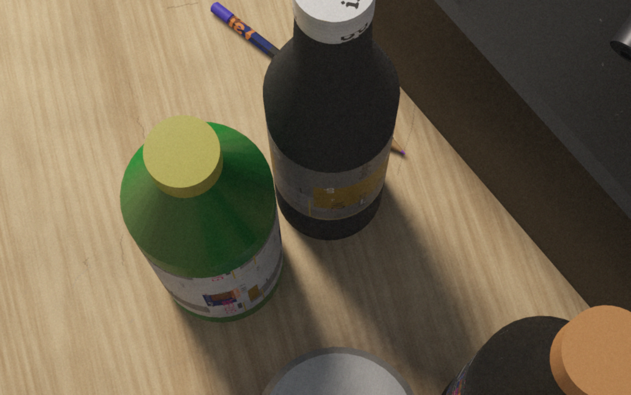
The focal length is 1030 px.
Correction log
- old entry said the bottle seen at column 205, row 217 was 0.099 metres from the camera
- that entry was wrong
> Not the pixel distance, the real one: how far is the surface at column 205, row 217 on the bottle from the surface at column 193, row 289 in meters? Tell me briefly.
Roughly 0.069 metres in a straight line.
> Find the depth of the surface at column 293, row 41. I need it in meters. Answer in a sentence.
It's 0.398 metres away.
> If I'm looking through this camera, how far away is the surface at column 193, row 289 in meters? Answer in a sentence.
That's 0.481 metres.
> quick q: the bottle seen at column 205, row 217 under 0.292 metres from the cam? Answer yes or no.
no
